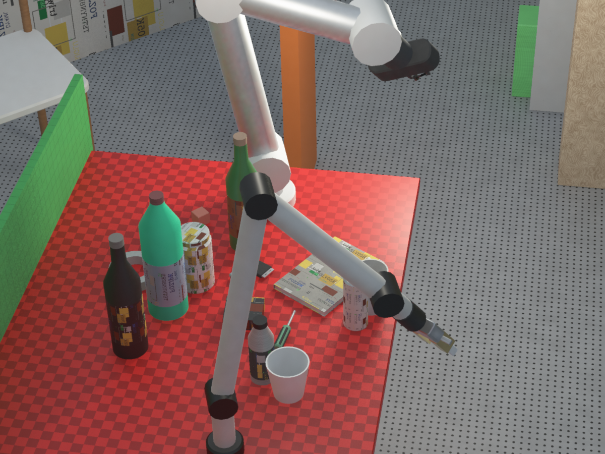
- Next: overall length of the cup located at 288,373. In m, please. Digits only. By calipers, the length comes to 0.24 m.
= 0.24
